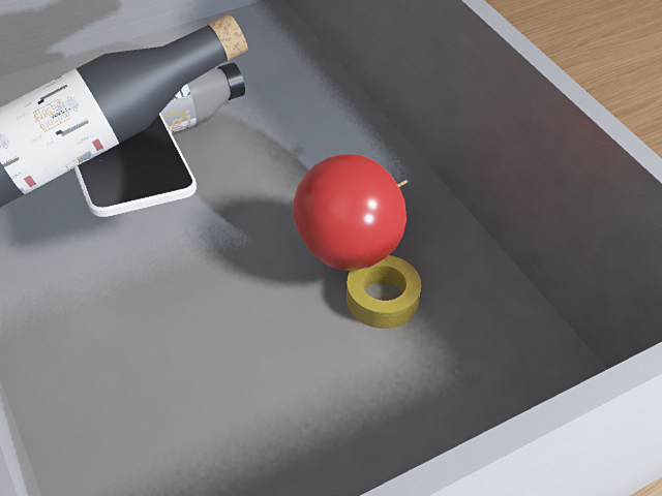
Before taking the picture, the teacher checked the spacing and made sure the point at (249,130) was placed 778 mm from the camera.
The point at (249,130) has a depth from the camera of 778 mm.
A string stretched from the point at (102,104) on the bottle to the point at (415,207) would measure 256 mm.
